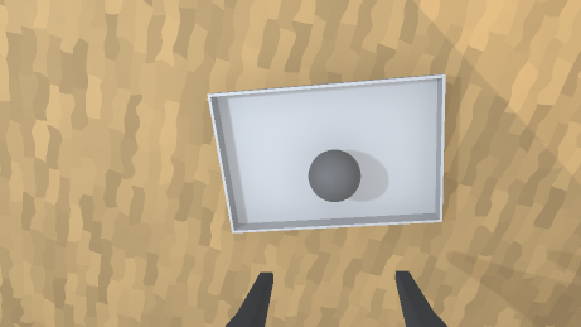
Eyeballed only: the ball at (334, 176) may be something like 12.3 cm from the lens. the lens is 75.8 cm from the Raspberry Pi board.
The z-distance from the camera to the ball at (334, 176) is 26.4 cm.
